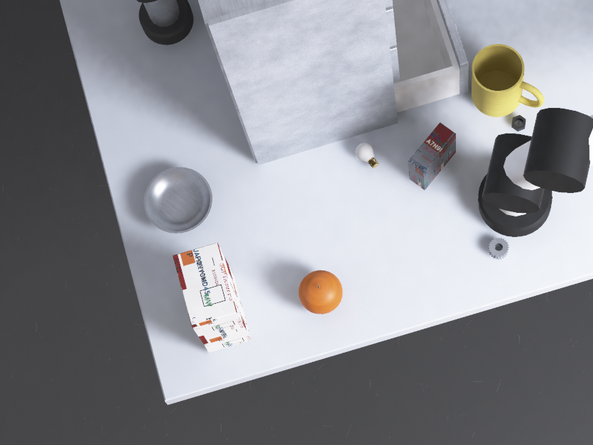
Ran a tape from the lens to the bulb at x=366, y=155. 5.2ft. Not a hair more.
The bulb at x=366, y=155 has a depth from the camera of 5.2ft.
